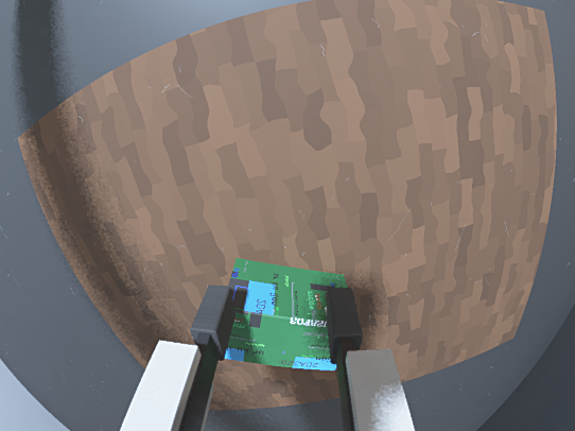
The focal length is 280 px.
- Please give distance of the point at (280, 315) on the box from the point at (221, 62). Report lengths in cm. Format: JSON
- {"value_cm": 13.6}
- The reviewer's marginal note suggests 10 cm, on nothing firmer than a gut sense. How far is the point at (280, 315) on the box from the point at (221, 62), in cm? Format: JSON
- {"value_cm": 13.6}
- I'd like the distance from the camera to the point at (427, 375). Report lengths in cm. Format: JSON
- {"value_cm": 24.2}
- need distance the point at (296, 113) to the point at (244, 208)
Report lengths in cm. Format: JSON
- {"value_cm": 6.3}
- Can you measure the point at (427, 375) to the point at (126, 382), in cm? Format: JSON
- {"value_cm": 35.3}
